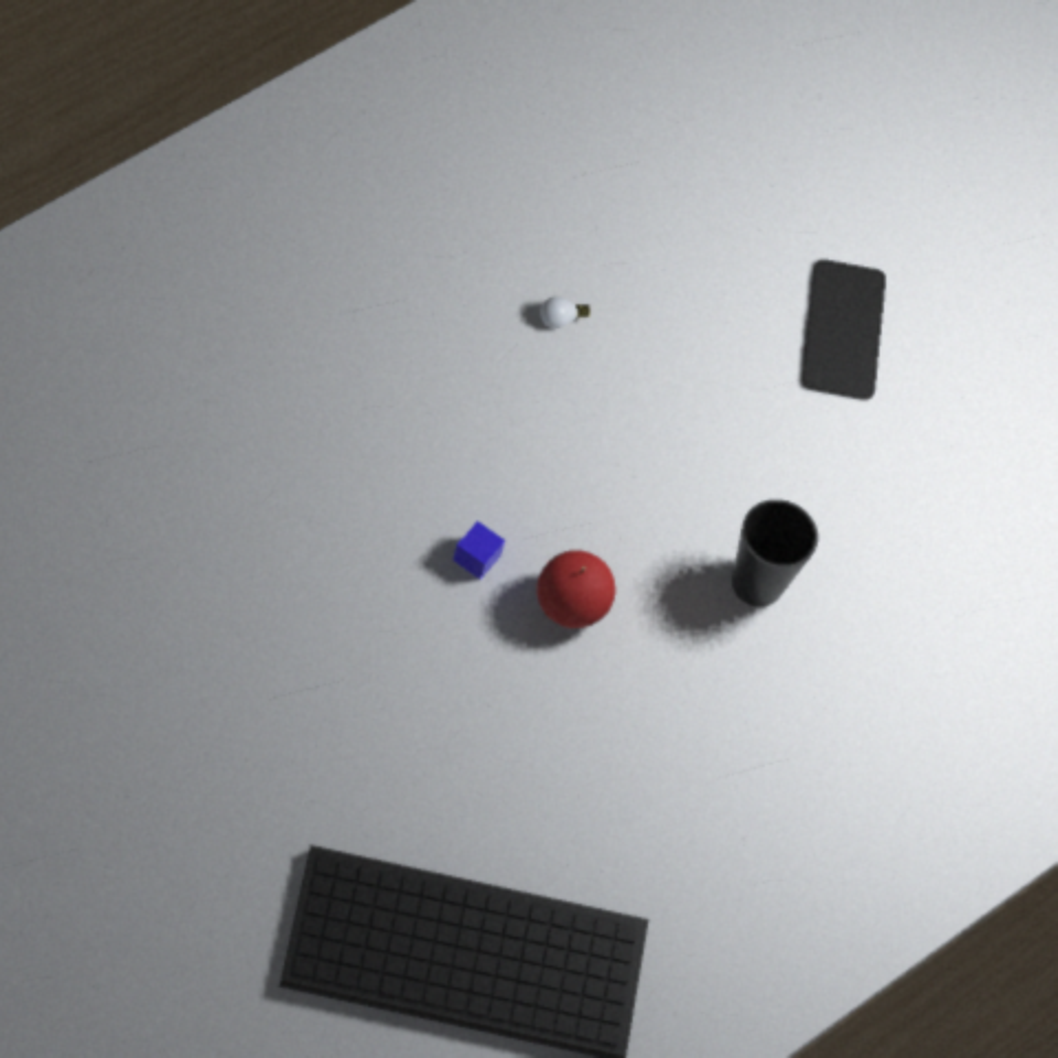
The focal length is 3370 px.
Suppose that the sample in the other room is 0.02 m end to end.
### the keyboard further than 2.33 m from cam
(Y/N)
Y

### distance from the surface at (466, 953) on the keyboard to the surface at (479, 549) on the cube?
0.38 m

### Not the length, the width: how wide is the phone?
0.07 m

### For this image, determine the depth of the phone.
3.22 m

